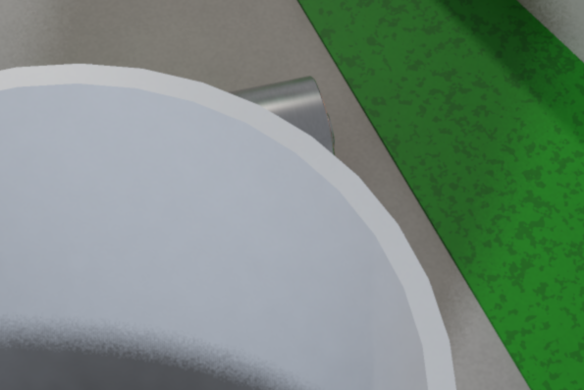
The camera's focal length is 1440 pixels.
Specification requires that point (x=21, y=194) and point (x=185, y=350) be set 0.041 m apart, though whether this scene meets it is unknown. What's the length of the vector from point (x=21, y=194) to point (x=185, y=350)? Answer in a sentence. The distance from point (x=21, y=194) to point (x=185, y=350) is 0.04 m.
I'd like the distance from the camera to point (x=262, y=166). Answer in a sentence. Measured from the camera, point (x=262, y=166) is 0.176 m away.
